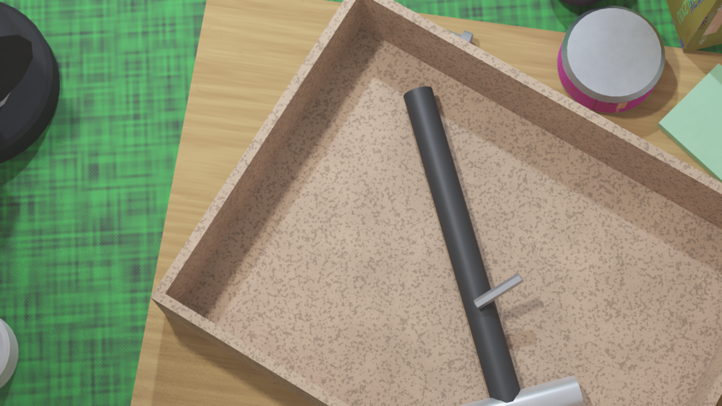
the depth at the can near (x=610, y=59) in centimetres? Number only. 110.3
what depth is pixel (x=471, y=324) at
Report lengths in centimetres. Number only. 106.1
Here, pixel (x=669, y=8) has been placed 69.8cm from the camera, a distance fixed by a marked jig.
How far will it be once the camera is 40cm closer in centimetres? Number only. 29.8
